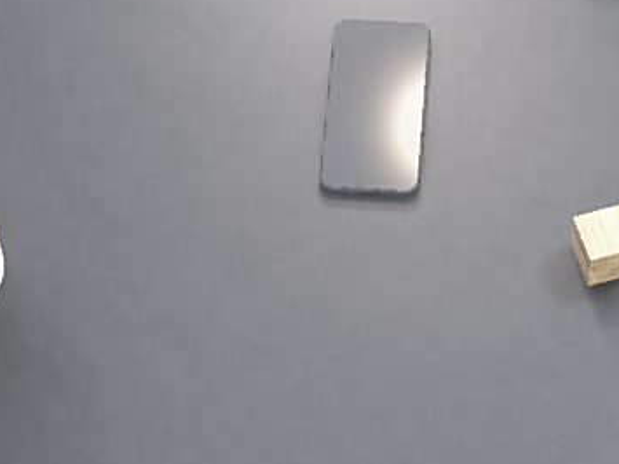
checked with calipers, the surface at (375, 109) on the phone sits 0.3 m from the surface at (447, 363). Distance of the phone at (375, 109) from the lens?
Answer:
2.67 m from the camera.
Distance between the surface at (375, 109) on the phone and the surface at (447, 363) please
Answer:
No need to estimate: it's 0.3 m.
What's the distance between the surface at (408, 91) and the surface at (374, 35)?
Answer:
0.08 m
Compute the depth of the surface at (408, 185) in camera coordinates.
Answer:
The depth is 2.62 m.
